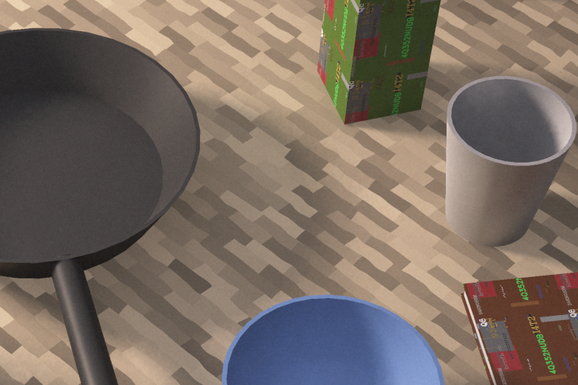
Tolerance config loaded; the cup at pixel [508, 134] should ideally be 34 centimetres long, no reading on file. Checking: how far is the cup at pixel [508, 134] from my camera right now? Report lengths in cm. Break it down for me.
Real size: about 11.9 cm
Endpoints: (509, 243), (512, 77)
Size in the image = sqrt((512 - 509)^2 + (243 - 77)^2) = 166 px
Focal length: about 1450 px
Depth = focal length * real size / size in the image = 1450 * 11.9 / 166 = 103.9 cm
